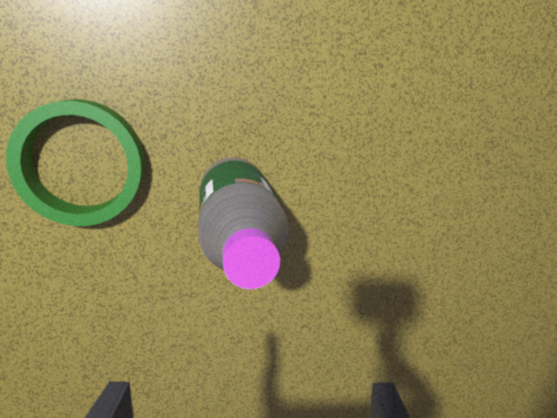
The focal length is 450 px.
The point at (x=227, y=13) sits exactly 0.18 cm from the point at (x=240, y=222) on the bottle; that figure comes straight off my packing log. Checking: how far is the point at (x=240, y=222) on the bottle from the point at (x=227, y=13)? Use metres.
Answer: 0.18 cm can't be right. It looks like about 0.18 m.
